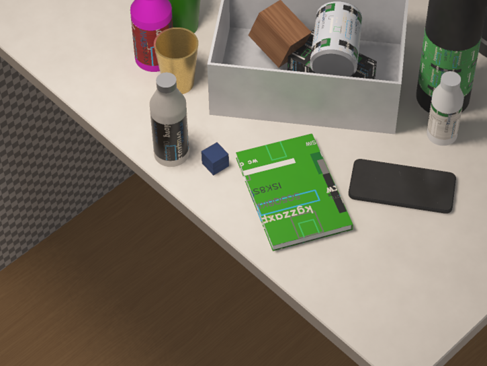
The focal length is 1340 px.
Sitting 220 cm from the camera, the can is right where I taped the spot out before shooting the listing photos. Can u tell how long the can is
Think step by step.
Distance = 220.0 cm (from the question)
Edge pixels: (332, 75), (340, 1)
Apparent size = sqrt((340 - 332)**2 + (75 - 1)**2) = 74 px
Physical size = distance * apparent size / focal length = 220.0 * 74 / 1340 = 12.1 cm
